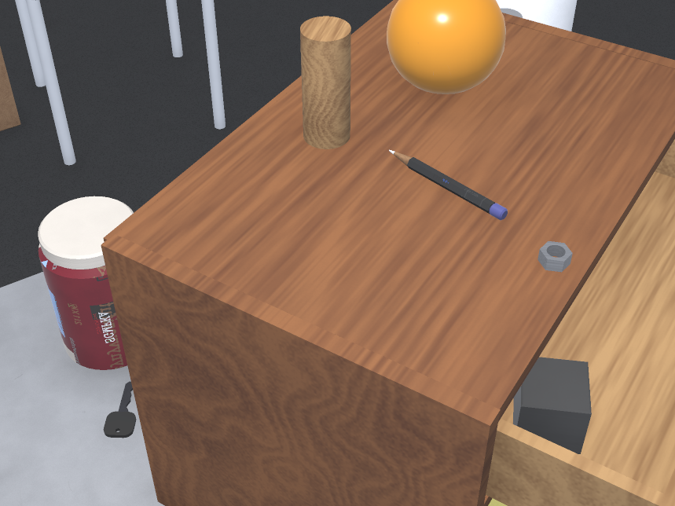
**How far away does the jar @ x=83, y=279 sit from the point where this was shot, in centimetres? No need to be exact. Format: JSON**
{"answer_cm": 76}

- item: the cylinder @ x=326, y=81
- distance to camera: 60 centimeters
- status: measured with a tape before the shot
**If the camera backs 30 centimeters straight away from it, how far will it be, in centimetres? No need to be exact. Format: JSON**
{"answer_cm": 90}

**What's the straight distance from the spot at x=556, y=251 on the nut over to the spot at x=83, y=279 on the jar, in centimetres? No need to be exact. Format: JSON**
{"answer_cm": 39}

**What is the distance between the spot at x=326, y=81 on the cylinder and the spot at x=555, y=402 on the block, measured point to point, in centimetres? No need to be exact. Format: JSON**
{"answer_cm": 24}

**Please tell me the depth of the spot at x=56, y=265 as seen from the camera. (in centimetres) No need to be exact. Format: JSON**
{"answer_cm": 76}

